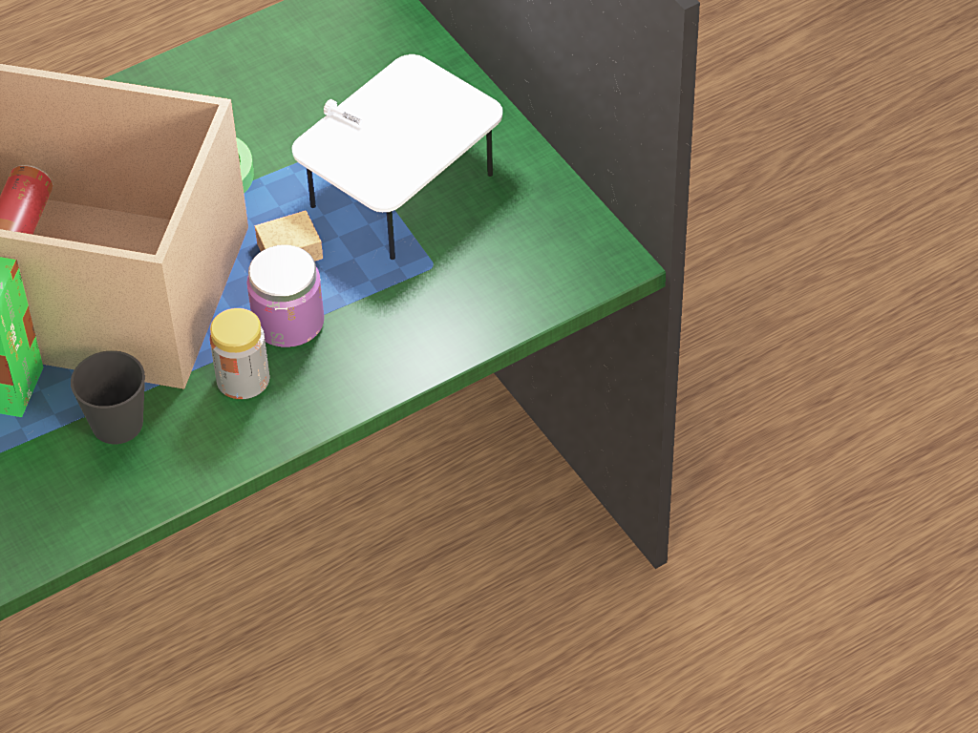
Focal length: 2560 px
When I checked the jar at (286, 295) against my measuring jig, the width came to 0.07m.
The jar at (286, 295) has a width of 0.07m.
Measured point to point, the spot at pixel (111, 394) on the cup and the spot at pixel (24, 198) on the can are 0.23m apart.
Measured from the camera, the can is 2.56m away.
